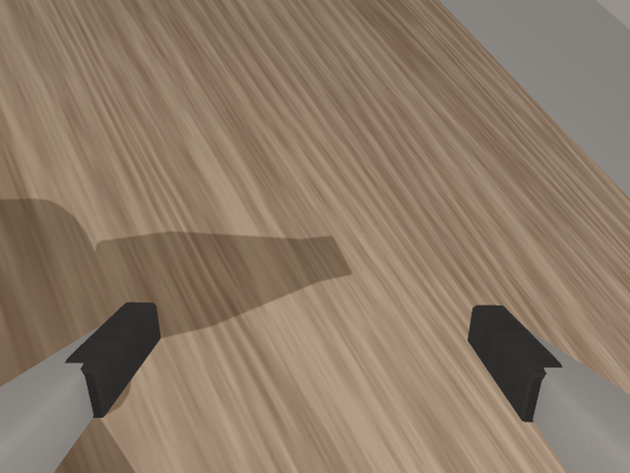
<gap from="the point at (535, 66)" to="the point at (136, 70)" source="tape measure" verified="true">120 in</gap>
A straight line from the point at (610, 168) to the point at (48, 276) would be 109.7 in long.
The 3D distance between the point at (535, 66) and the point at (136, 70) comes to 120 in.
